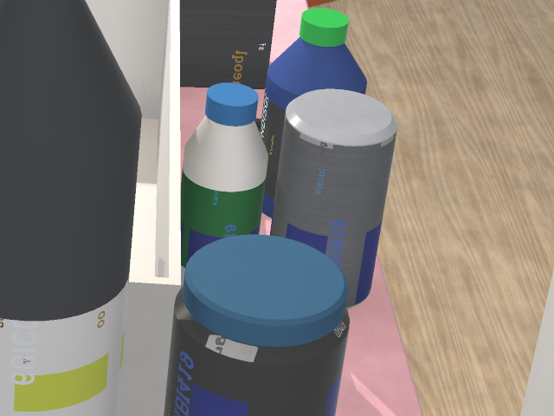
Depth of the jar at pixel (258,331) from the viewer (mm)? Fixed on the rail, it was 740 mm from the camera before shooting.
740 mm
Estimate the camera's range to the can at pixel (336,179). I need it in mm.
~975 mm
